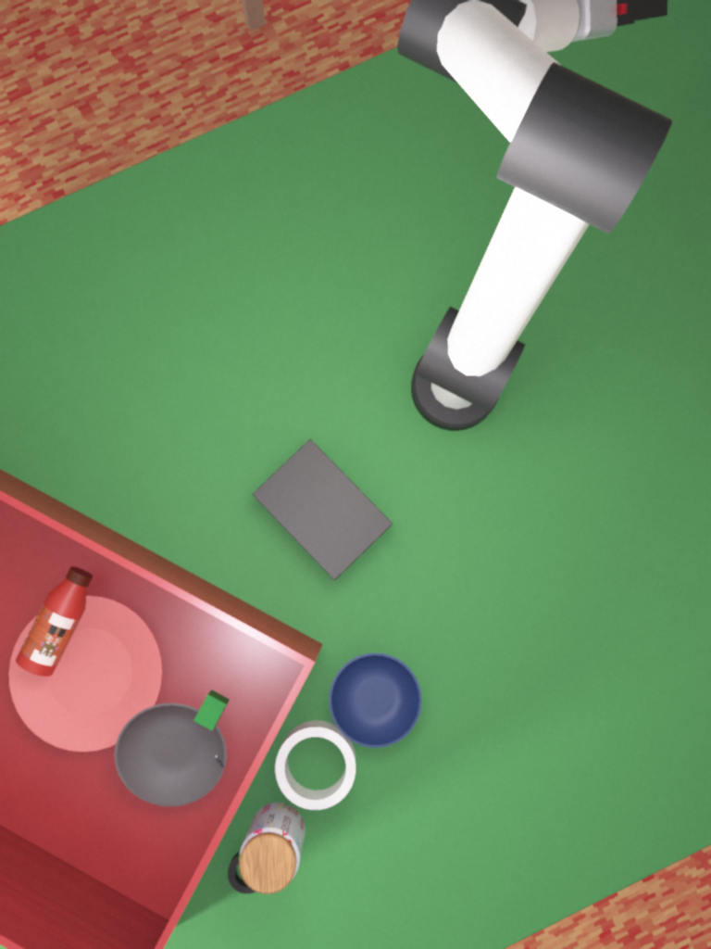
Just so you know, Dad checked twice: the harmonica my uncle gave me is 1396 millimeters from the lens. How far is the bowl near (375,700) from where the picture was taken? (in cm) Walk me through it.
Real size ~ 11.6 cm
Opposite edges: (333, 720), (415, 679)
Apparent size = sqrt((415 - 333)**2 + (720 - 679)**2) = 92 px
Focal length ~ 880 px
Depth = focal length * real size / apparent size = 880 * 11.6 / 92 = 111.0 cm
